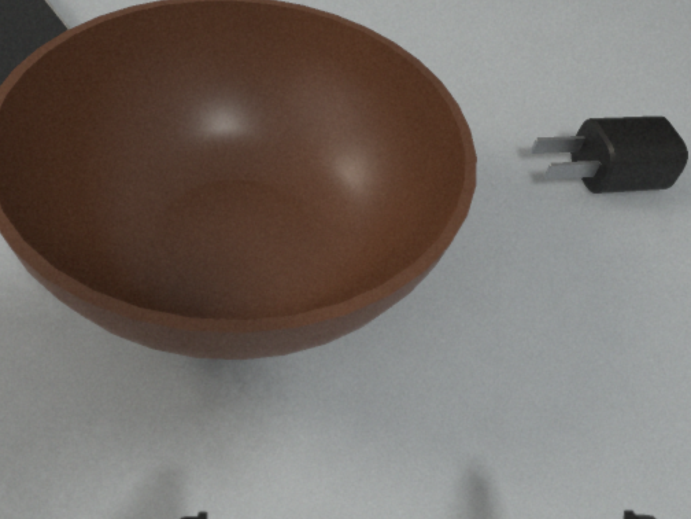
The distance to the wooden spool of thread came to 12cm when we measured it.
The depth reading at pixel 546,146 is 24cm.
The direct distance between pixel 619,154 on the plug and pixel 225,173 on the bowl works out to 13cm.
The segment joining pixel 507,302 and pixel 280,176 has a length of 8cm.
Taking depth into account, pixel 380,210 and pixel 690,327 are 10cm apart.
